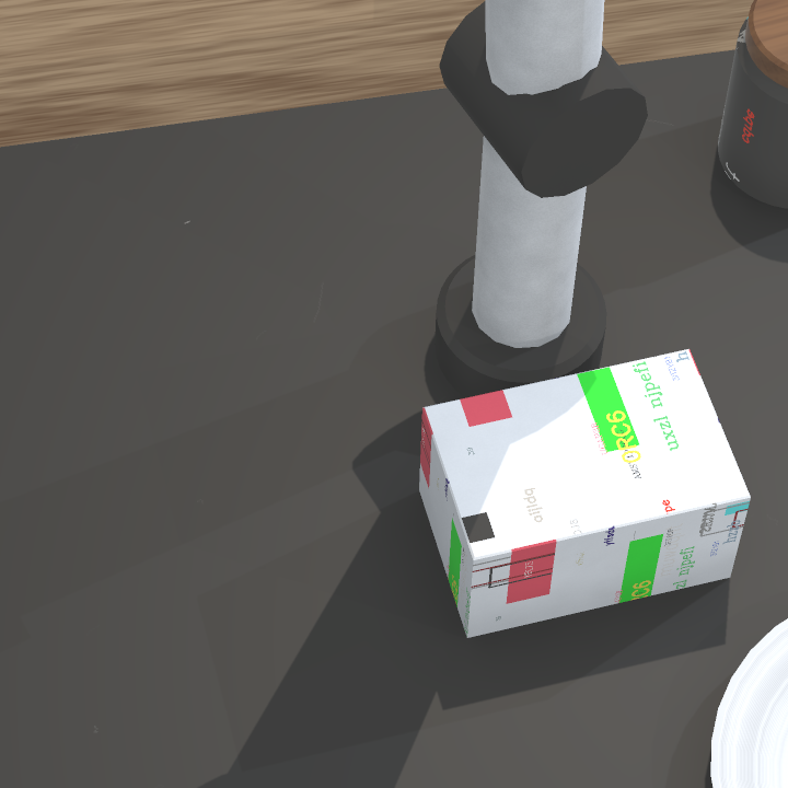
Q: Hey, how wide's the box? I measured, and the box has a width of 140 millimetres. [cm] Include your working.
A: Physical size ≈ 14.0 cm (as stated)
No estimate is needed, so the answer is 14.0 cm.
